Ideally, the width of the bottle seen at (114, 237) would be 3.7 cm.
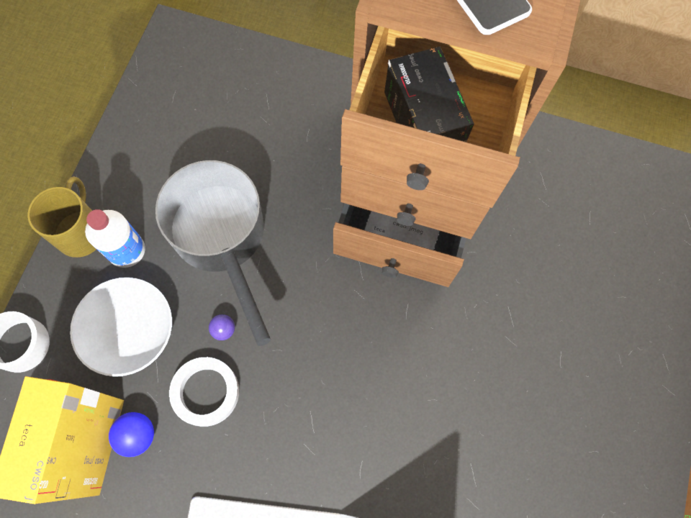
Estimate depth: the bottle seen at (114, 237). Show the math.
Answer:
Real span ≈ 6.3 cm
Endpoints: (100, 251), (128, 222)
Apparent span = √((128 - 100)² + (251 - 222)²) = 40 px
Focal length ≈ 630 px
Depth = focal length × real span / apparent span = 630 × 6.3 / 40 = 99.2 cm
